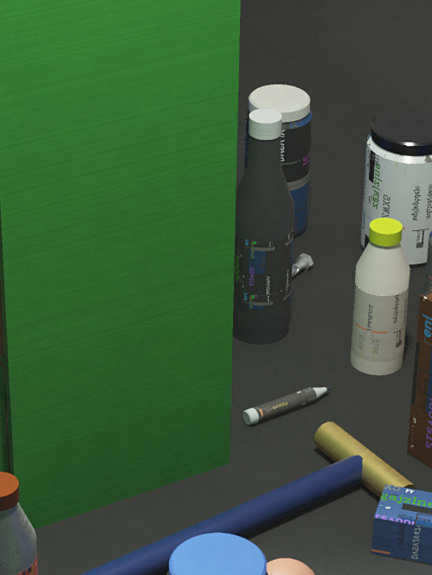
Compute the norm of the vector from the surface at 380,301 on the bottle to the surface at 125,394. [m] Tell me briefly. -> The distance is about 0.3 m.
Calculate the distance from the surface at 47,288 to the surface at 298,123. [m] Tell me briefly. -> Around 0.5 m, point to point.
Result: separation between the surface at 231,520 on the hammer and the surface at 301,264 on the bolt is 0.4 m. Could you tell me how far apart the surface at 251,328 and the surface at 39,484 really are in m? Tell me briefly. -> It comes to 0.3 m.
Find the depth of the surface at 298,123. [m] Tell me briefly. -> It's 1.8 m away.
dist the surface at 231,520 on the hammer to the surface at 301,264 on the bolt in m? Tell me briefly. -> Using the given value, 0.4 m.
